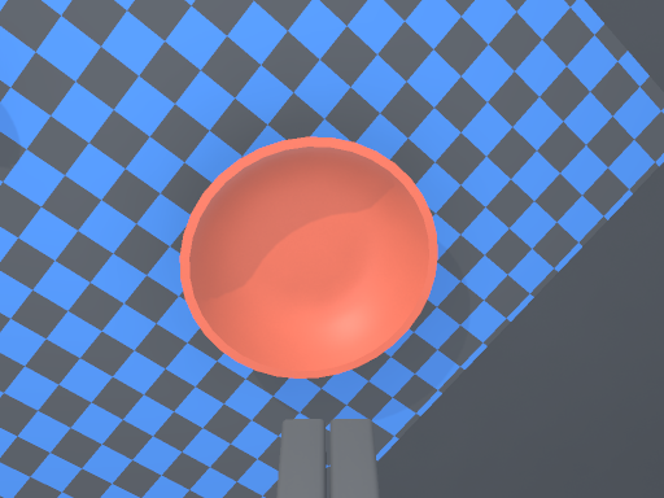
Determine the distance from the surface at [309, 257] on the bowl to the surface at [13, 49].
11.3 cm
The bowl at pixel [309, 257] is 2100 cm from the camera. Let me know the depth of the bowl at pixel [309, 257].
It looks closer to 22.1 cm, so I'd double-check that 2100 cm.
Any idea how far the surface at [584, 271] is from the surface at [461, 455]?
9.5 cm
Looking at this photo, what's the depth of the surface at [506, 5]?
20.5 cm
